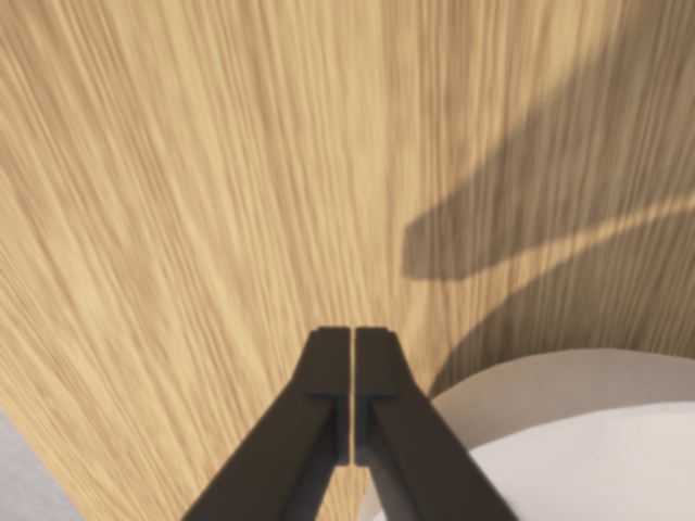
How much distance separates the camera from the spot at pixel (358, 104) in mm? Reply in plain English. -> The depth of the spot at pixel (358, 104) is 91 mm.
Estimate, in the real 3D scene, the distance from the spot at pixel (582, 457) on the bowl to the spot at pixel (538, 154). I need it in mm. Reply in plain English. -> Taking depth into account, the spot at pixel (582, 457) on the bowl and the spot at pixel (538, 154) are 127 mm apart.
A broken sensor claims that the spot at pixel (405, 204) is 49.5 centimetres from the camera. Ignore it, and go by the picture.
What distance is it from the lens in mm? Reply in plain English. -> Along the camera's viewing axis, the spot at pixel (405, 204) is 102 mm out.
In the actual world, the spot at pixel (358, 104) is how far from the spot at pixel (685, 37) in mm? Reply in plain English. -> A string stretched from the spot at pixel (358, 104) to the spot at pixel (685, 37) would measure 79 mm.
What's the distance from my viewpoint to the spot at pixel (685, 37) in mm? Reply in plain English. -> Relative to the camera, the spot at pixel (685, 37) sits at a depth of 82 mm.
